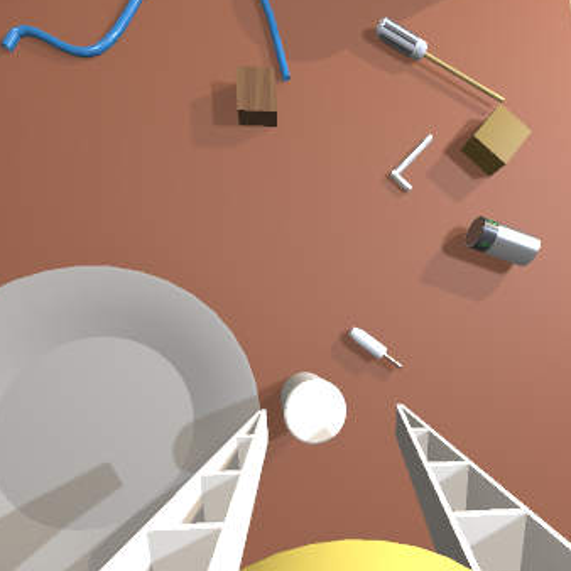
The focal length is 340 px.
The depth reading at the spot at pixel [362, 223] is 27.3 centimeters.
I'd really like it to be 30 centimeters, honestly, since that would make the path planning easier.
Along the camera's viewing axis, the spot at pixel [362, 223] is 27.3 centimeters out.
